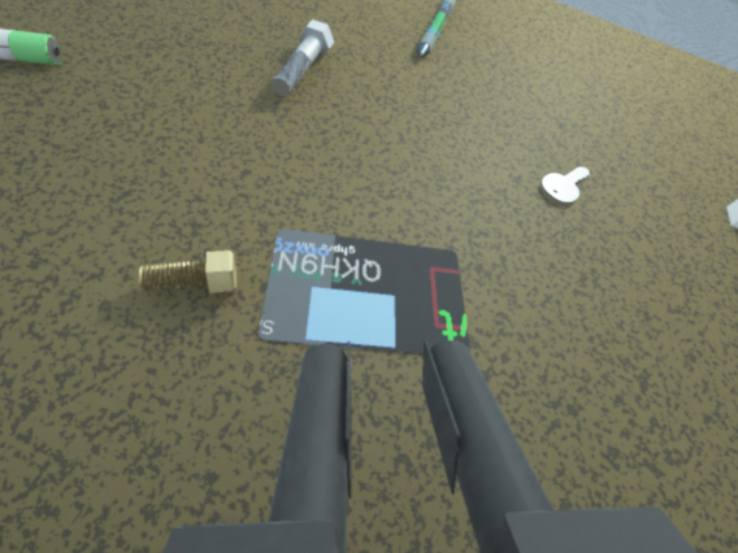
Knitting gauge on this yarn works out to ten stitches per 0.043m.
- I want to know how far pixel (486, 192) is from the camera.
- Maybe 0.21m.
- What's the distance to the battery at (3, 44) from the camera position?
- Around 0.186m.
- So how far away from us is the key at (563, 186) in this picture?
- The depth is 0.22m.
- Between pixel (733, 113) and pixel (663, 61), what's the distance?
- My estimate is 0.079m.
